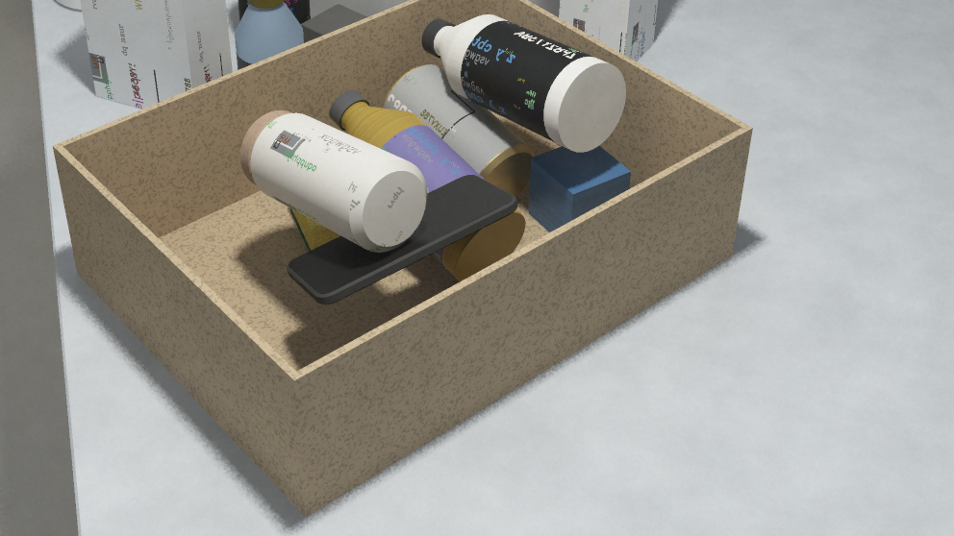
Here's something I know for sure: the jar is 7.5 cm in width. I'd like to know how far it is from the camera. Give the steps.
Actual size = 7.5 cm (your figure)
Edges: (312, 219), (353, 136)
Size in pixels = √((353 − 312)² + (219 − 136)²) = 93 px
Focal length ≈ 1410 px
Distance = focal length × actual size / size in pixels = 1410 × 7.5 / 93 = 113.7 cm
